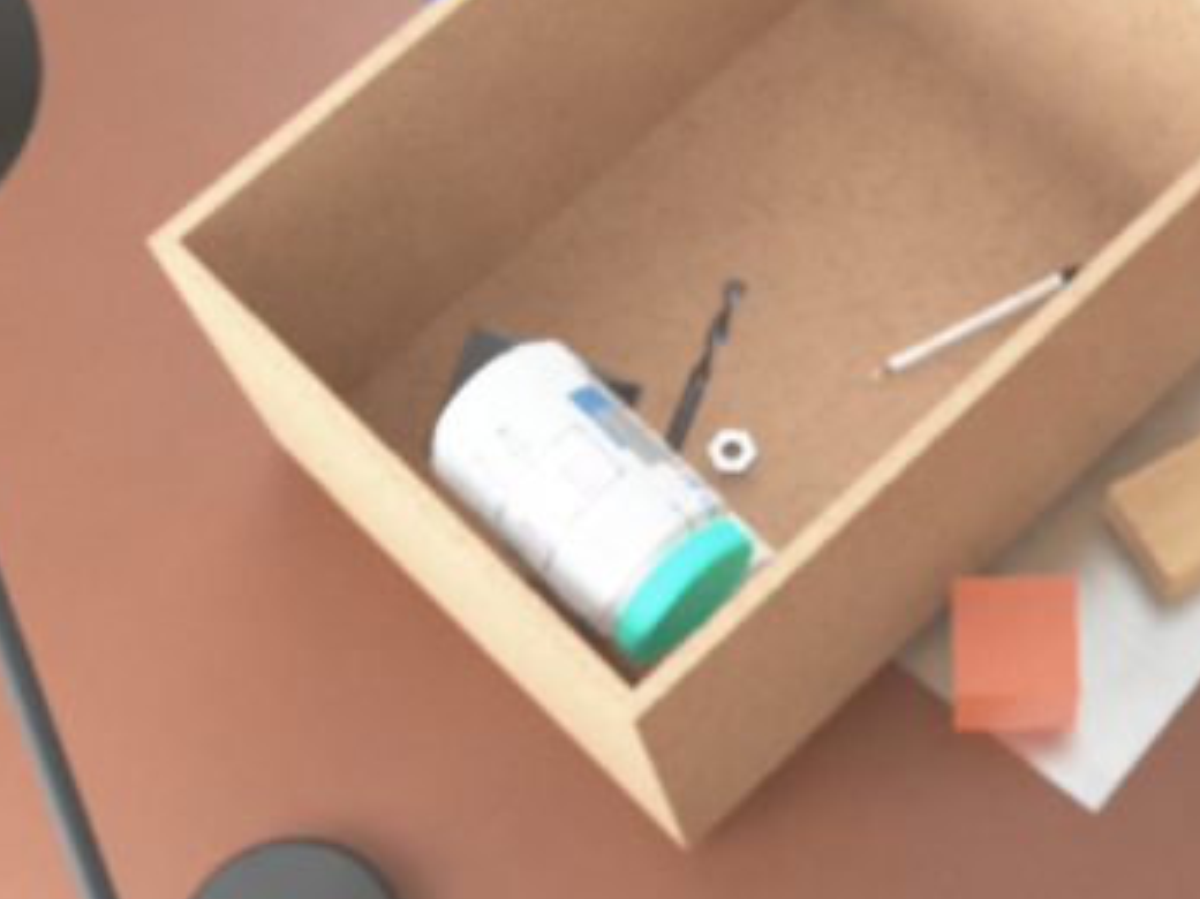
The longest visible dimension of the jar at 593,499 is 135mm.
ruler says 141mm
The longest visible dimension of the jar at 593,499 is 141mm.
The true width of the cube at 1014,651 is 58mm.
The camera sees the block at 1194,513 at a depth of 1253mm.
